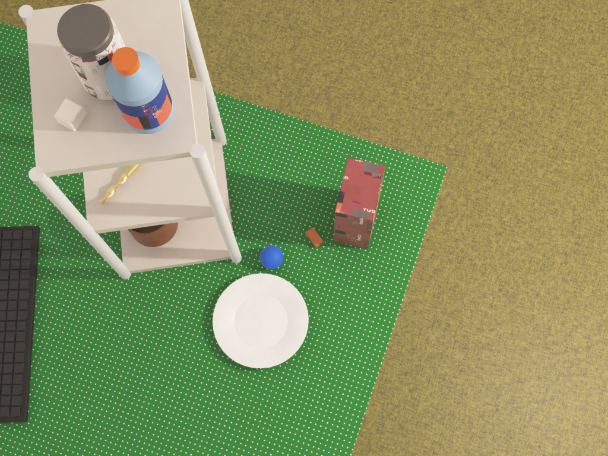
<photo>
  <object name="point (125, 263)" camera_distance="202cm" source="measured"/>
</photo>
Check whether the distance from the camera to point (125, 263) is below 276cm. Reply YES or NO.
YES
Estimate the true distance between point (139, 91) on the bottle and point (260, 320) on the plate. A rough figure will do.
82cm
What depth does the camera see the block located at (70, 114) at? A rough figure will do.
140cm
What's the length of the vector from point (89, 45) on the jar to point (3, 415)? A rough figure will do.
98cm
